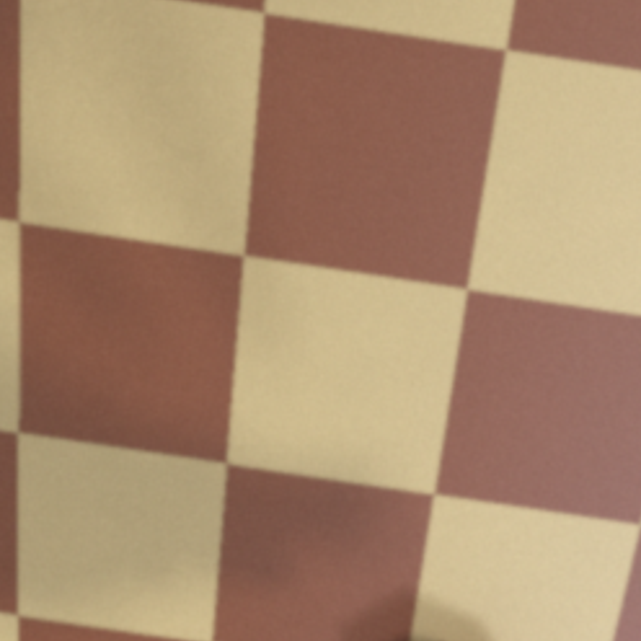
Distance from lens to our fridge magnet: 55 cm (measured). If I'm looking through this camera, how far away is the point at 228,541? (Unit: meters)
roughly 0.206 m

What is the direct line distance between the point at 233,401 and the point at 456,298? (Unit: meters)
roughly 0.053 m

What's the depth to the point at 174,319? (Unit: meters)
roughly 0.196 m

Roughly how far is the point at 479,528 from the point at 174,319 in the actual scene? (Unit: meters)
roughly 0.08 m

